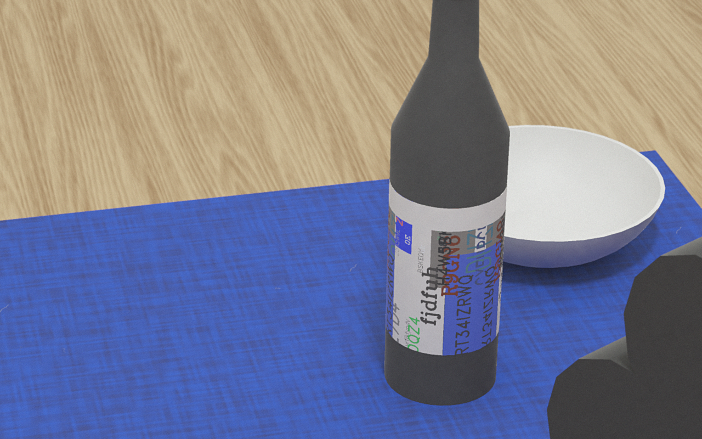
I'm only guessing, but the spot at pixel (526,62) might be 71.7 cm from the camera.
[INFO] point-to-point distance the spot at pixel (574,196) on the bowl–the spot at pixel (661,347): 63.1 cm.
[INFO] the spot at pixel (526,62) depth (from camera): 351 cm.
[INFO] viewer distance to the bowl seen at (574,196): 169 cm.
